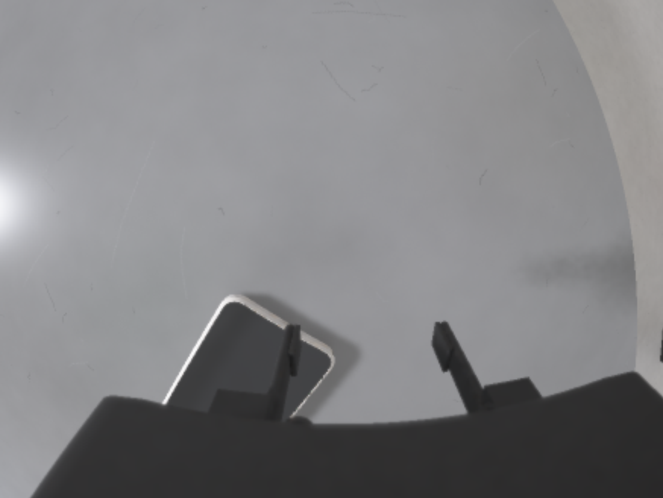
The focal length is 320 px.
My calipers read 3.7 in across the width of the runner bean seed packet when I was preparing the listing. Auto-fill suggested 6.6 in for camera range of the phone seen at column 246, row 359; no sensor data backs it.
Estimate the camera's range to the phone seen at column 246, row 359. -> Around 6.8 in
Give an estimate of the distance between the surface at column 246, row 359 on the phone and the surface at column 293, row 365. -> Around 3.5 in
